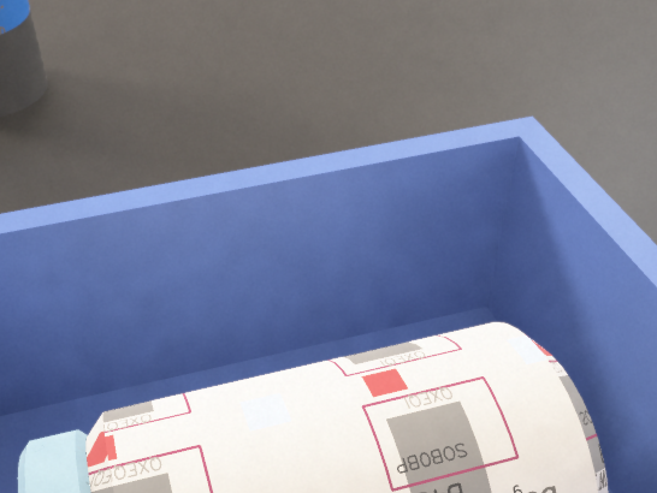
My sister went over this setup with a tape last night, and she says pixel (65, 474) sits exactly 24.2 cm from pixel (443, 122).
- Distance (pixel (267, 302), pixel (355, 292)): 2.6 cm.
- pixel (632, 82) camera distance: 37.4 cm.
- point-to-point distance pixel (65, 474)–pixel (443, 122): 24.2 cm.
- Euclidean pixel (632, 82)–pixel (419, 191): 19.1 cm.
